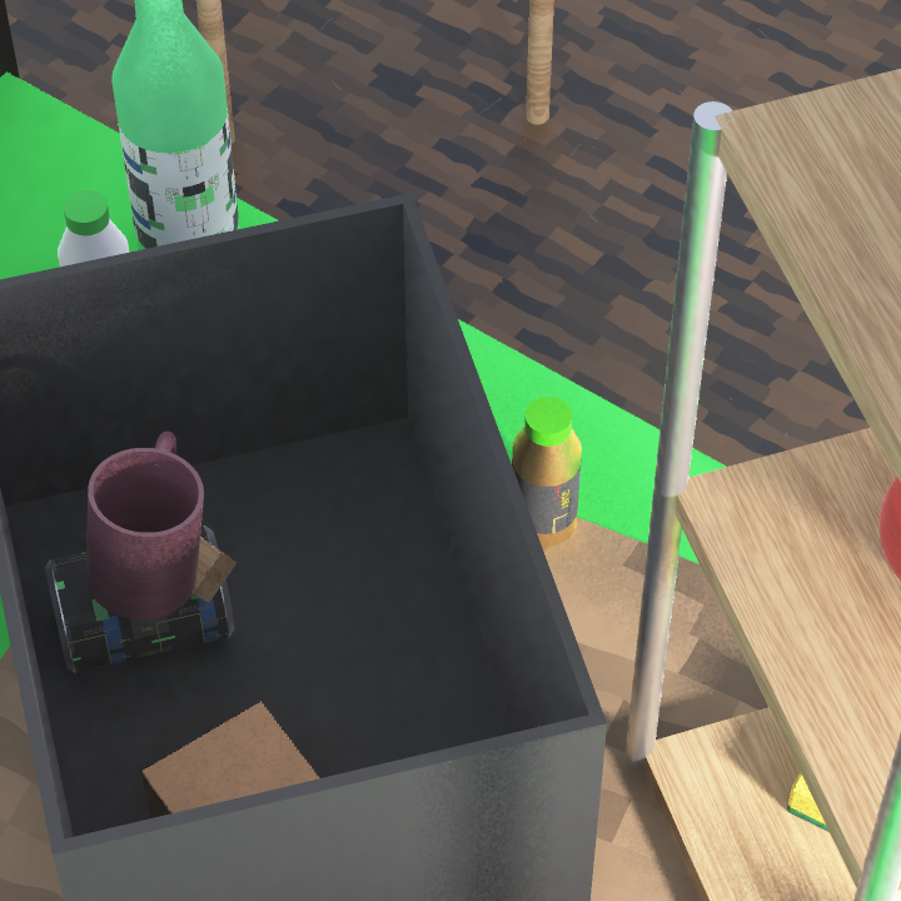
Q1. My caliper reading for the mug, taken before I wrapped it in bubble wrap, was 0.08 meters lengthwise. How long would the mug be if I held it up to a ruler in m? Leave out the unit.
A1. 0.08

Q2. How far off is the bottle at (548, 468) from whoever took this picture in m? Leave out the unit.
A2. 1.24

